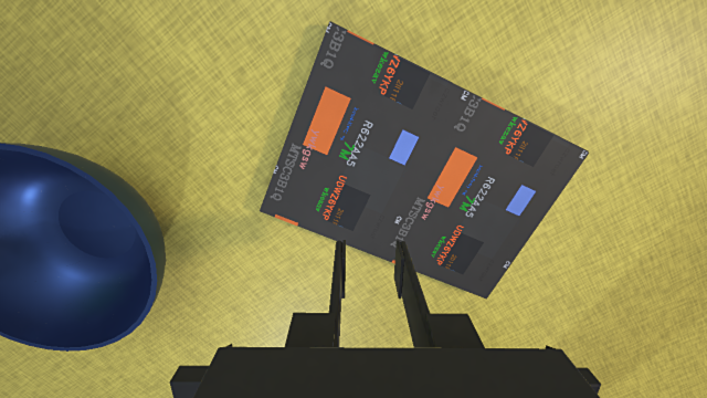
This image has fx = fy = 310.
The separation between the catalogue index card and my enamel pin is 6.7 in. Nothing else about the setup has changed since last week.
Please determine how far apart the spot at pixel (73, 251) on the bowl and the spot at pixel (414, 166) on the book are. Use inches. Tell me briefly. Straight line: 9.6 in.
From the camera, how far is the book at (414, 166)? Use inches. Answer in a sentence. I'd estimate 7.7 in.
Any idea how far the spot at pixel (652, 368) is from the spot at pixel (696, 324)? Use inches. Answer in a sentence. I get 2.1 in.
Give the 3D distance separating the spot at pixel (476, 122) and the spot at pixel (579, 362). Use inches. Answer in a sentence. They're about 9.4 in apart.
